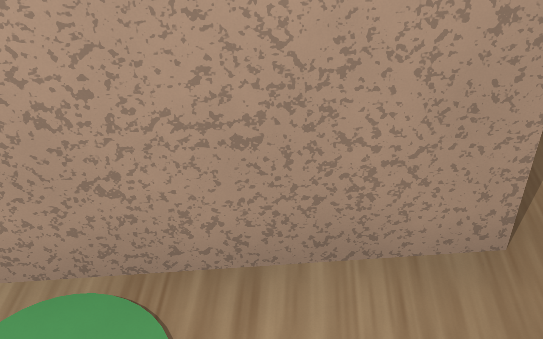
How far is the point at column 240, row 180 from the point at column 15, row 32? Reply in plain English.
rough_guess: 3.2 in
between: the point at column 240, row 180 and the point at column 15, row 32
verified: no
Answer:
Around 4 in, point to point.
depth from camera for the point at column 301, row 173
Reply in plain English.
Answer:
That's 9.4 in.
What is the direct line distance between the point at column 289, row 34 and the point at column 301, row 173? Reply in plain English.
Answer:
About 2.5 in apart.
